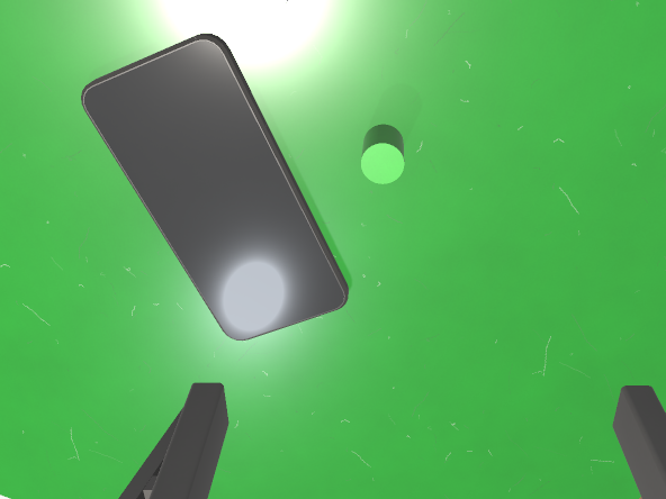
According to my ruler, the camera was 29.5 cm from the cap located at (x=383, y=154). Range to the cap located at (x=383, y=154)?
29.5 cm.

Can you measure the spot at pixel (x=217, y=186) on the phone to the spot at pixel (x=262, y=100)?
4.7 cm.

